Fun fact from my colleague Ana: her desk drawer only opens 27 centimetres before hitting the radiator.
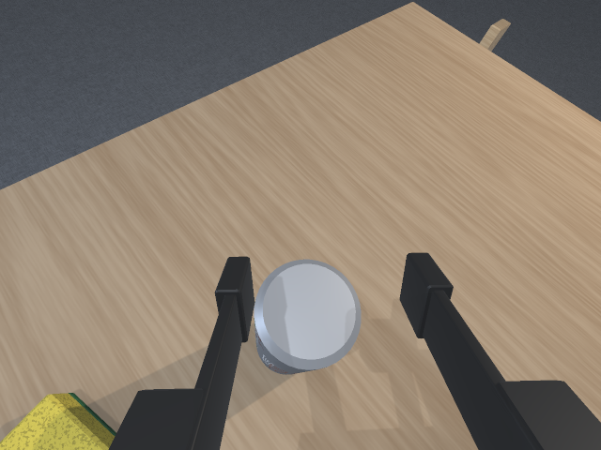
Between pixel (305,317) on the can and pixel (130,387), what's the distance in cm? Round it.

roughly 18 centimetres

